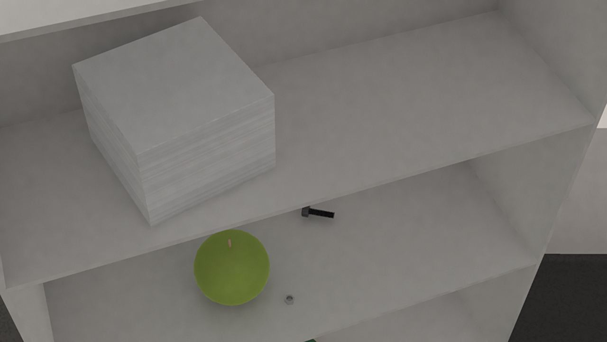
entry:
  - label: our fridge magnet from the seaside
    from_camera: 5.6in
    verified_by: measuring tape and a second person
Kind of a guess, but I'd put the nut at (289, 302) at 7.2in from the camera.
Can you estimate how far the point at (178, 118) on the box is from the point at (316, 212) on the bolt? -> approx 13.7in
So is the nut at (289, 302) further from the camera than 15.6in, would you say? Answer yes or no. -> Yes
